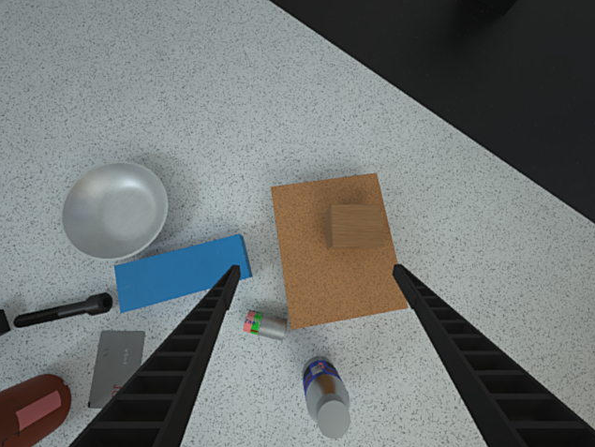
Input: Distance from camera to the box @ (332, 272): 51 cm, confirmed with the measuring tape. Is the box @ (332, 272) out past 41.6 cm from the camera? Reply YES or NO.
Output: YES
